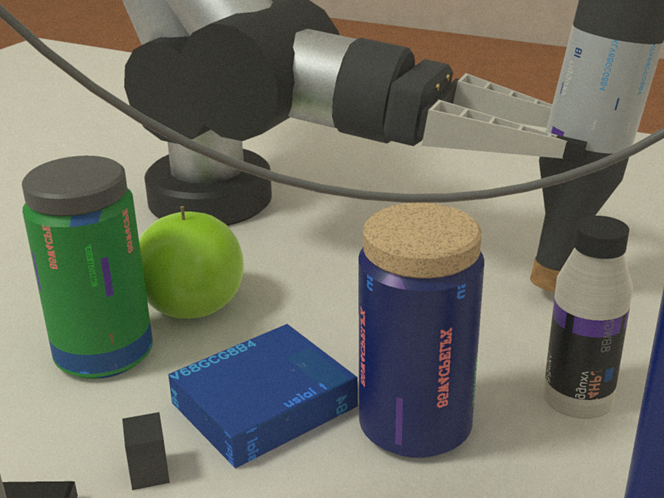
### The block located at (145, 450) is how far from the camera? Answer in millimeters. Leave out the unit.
504

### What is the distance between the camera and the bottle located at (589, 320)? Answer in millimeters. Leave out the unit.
529

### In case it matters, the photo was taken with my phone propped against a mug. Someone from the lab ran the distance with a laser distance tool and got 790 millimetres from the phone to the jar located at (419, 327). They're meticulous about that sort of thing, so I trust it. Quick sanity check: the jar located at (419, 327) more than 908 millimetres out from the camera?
No

